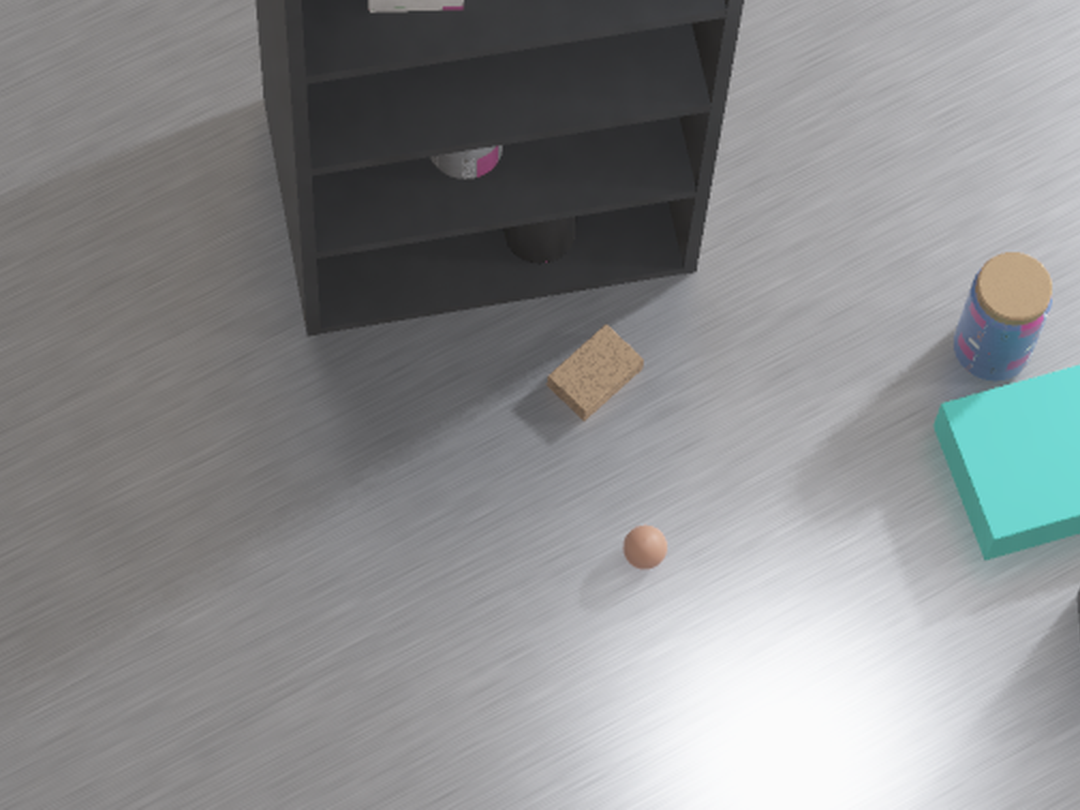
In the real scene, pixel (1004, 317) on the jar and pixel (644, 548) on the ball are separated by 0.38m, point to point.
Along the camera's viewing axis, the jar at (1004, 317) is 3.16m out.
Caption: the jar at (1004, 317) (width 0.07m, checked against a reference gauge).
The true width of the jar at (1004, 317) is 0.07m.
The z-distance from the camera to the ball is 3.18m.
